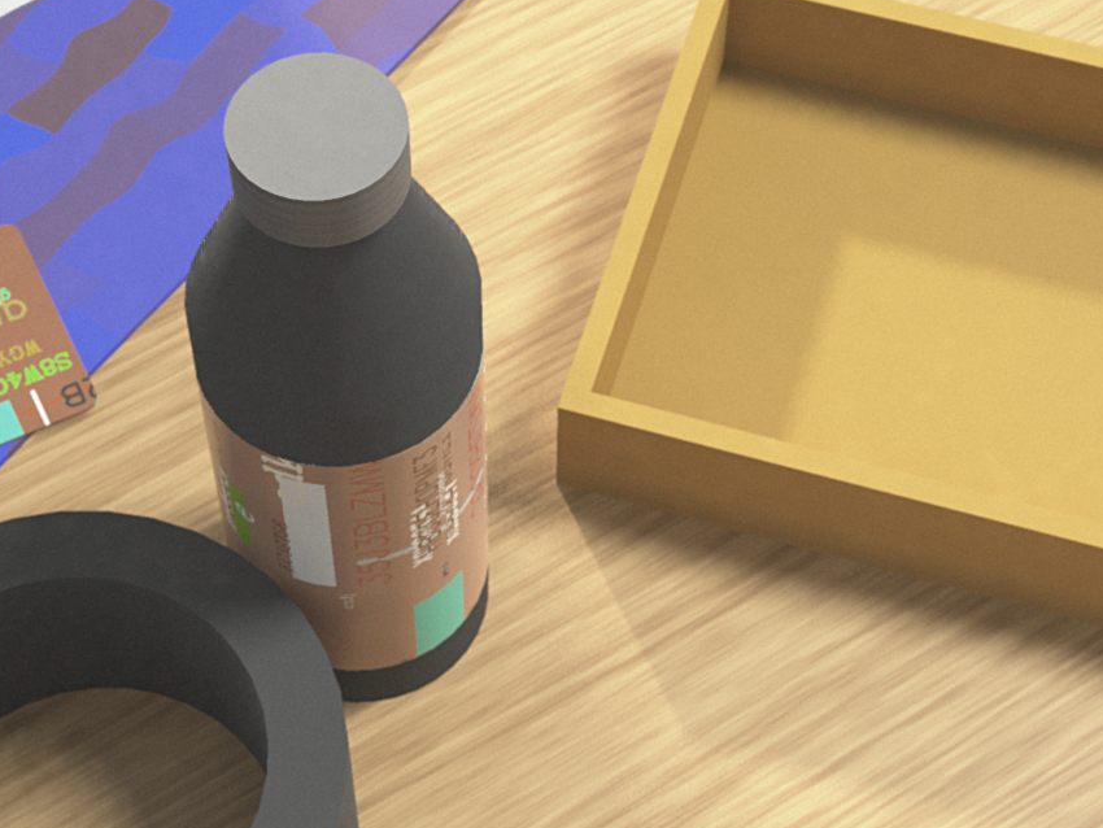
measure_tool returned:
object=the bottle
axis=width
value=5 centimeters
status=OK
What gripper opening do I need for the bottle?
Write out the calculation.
Real size = 5.0 cm (as stated)
So the width is 5.0 cm.
